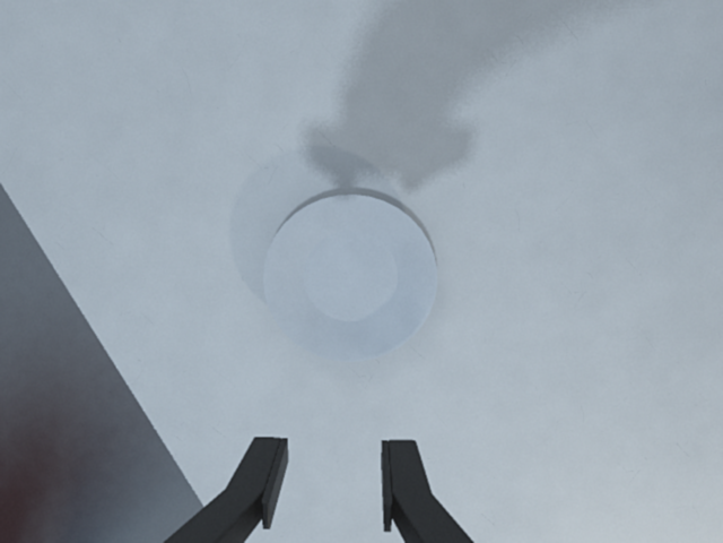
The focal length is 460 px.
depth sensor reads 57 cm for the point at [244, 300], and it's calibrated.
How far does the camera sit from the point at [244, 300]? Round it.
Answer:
Along the camera's viewing axis, the point at [244, 300] is 57 cm out.
